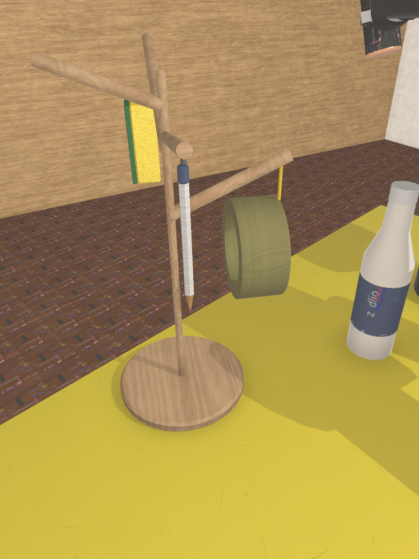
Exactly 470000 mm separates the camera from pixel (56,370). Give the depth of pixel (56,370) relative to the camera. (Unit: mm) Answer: About 1725 mm, going by the photo. Is 470000 mm a typo?
